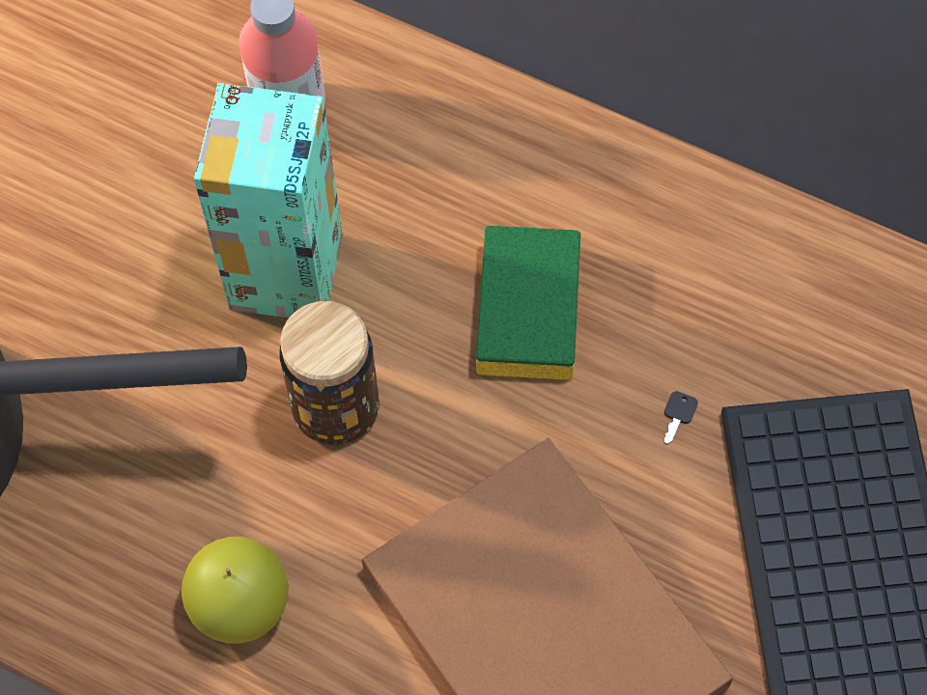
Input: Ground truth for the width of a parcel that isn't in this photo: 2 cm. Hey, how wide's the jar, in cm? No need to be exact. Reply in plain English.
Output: Somewhere near 6 cm.
